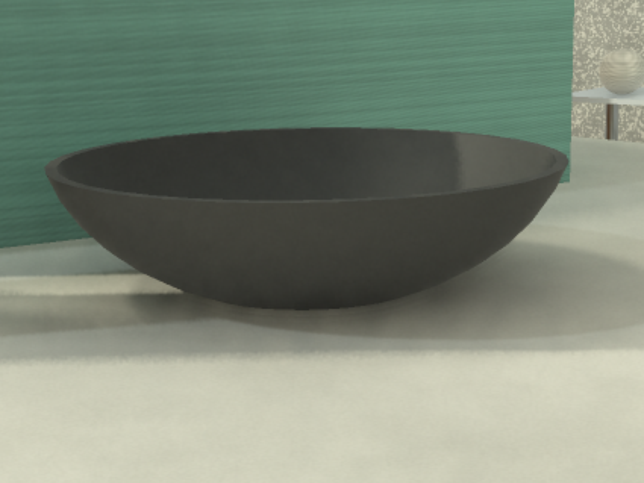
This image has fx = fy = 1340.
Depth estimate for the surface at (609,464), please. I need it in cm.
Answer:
22.3cm
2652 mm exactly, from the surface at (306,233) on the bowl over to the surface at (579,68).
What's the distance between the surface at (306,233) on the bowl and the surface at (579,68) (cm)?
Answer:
265.2cm
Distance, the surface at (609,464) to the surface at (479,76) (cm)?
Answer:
26.3cm
